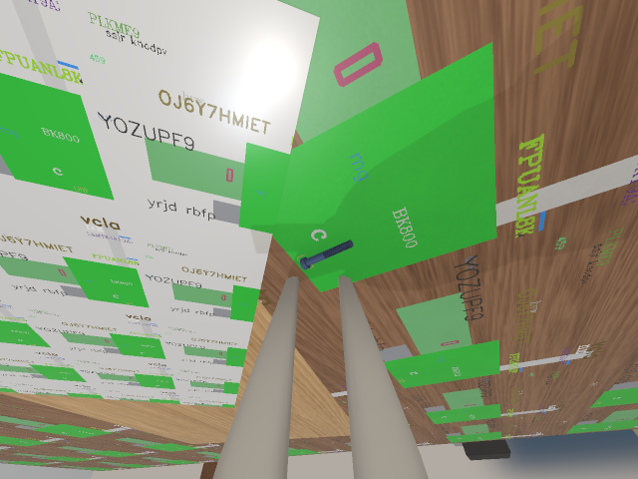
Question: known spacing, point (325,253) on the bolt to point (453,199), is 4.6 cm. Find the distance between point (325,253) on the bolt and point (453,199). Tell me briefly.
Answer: I'll go with the given 4.6 cm.

